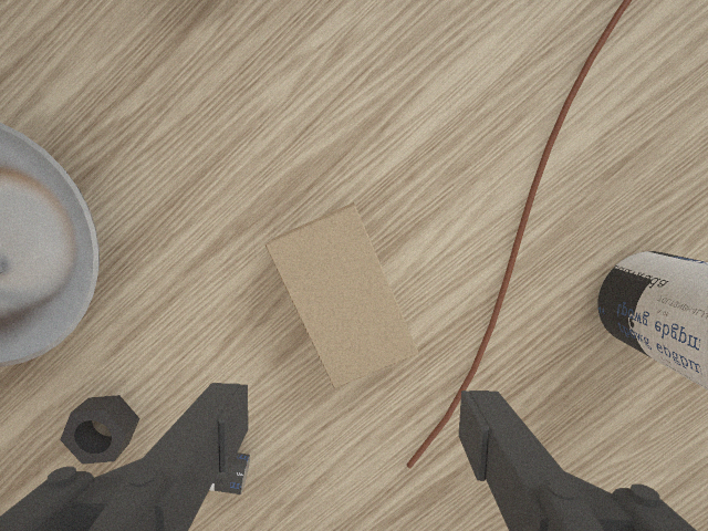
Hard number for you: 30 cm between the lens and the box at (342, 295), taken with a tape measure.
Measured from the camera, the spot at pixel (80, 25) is 30 cm away.
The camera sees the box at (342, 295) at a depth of 30 cm.
